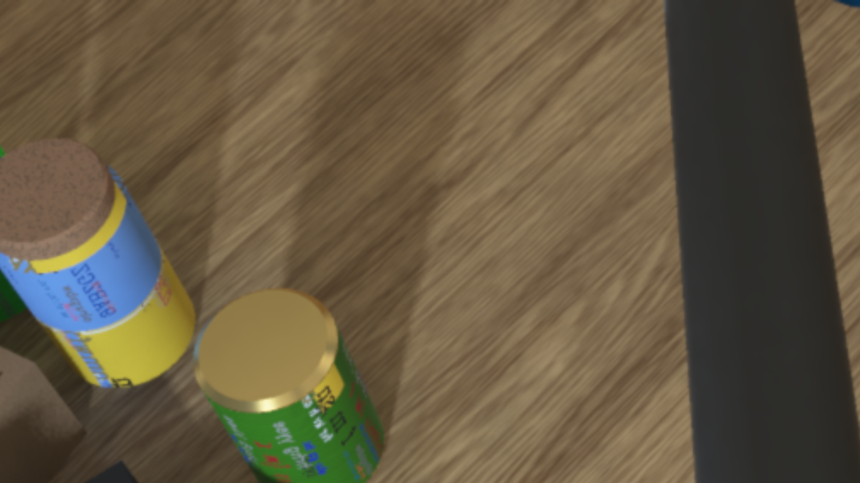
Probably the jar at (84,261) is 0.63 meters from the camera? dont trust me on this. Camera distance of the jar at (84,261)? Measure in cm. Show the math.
True size ≈ 7.6 cm
Opposite edges: (26, 304), (144, 220)
Size in the image = √((144 − 26)² + (304 − 220)²) = 145 px
Focal length ≈ 1800 px
Distance from the camera = focal length × true size ÷ size in the image = 1800 × 7.6 ÷ 145 = 94.3 cm
